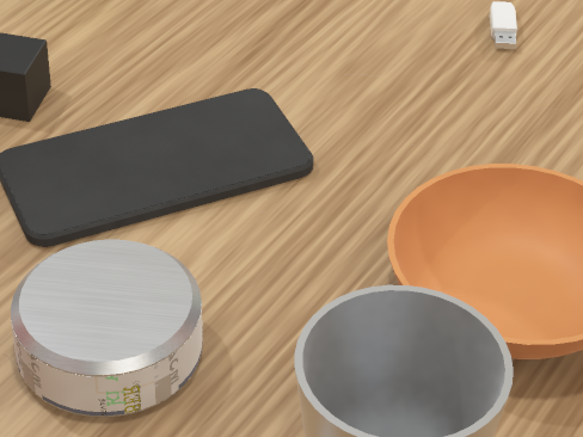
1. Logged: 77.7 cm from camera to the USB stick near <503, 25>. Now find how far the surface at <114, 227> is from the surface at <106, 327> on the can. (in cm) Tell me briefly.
It comes to 9.2 cm.
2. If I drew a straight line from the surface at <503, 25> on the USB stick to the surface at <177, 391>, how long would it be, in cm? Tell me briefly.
Straight line: 29 cm.
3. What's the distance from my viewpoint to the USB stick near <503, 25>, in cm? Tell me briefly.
I'll go with the given 77.7 cm.
